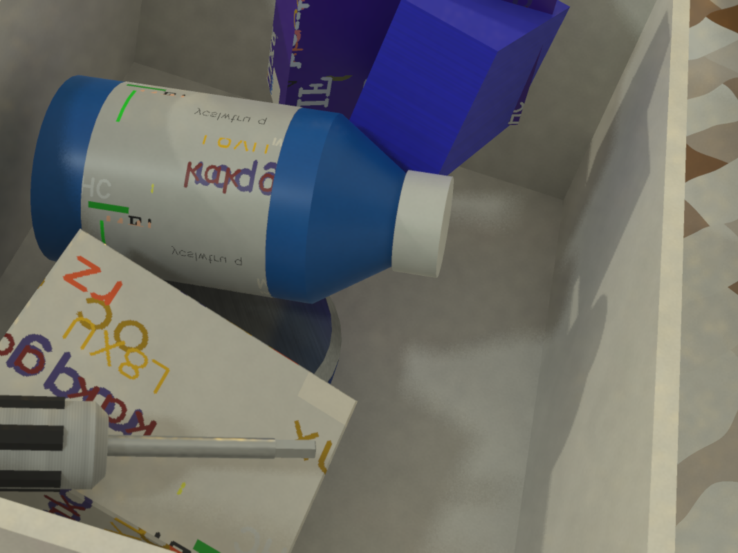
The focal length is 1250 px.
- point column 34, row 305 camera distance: 31.9 centimetres
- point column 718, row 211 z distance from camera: 55 centimetres
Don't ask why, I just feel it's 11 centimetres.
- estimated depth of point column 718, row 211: 55 centimetres
